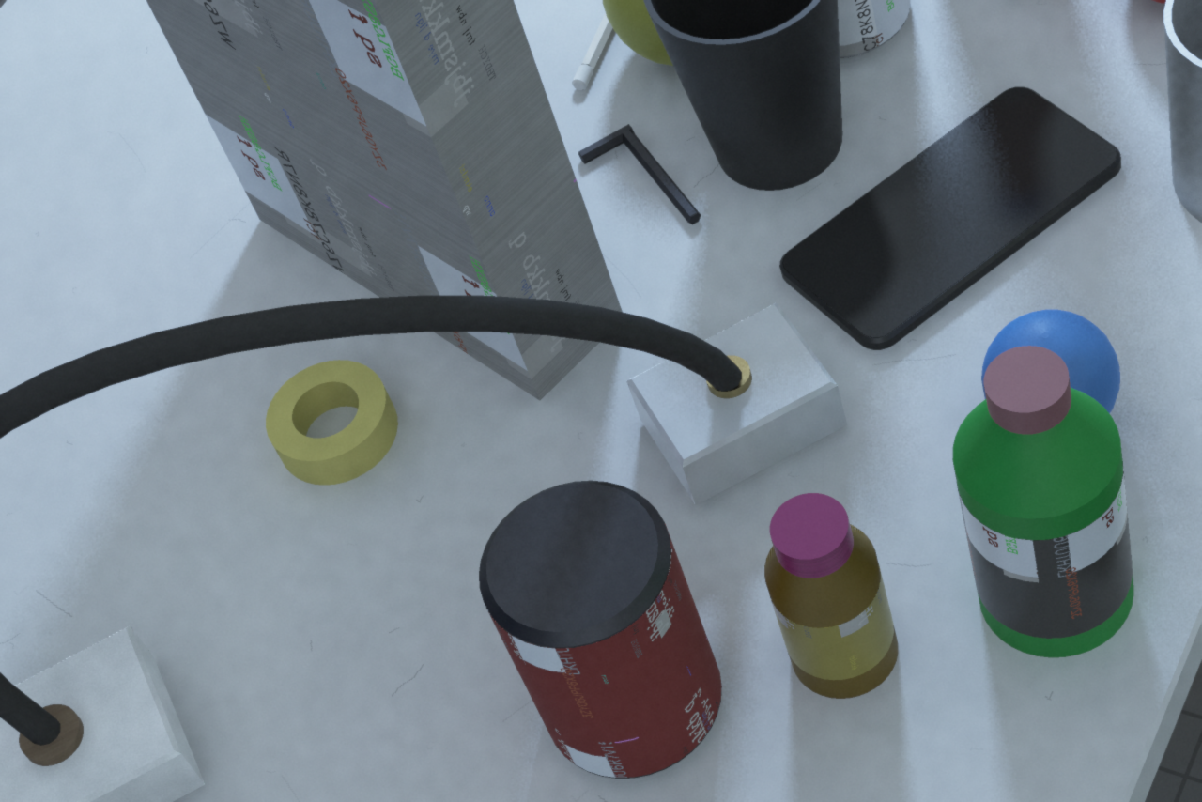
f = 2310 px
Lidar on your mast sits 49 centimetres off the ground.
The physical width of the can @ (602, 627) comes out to 7.2 centimetres.
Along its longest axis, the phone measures 15.4 centimetres.
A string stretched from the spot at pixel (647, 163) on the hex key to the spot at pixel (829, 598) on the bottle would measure 31.8 centimetres.
